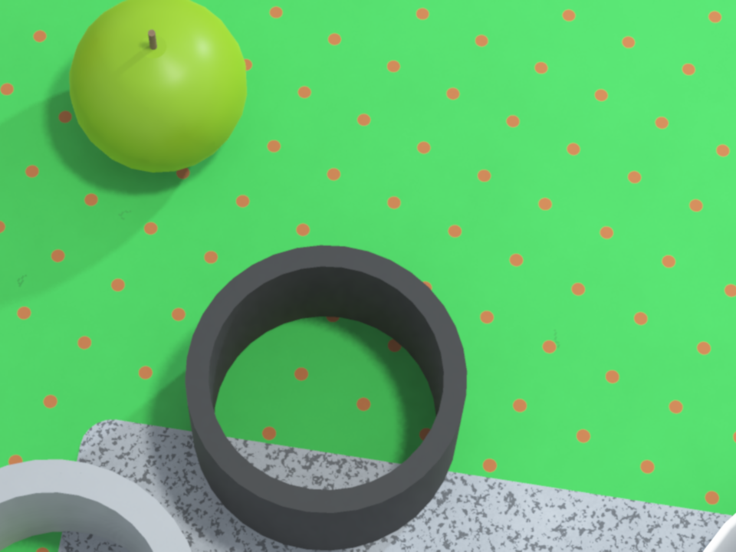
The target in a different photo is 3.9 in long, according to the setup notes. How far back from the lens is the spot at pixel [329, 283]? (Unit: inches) 30.6
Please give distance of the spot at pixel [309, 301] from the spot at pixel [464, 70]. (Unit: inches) 4.4
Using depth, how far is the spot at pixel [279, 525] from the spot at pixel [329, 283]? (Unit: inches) 3.3
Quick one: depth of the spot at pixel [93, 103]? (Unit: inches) 30.9
